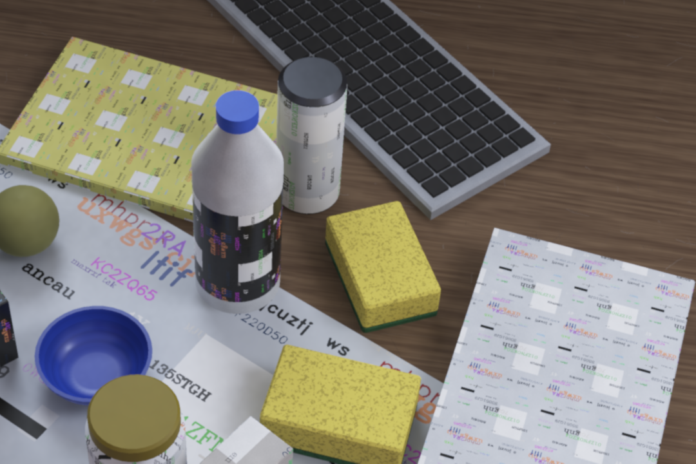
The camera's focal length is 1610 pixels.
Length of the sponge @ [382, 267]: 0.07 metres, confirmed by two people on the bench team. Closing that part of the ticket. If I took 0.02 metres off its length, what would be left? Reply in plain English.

It works out to 0.05 metres.

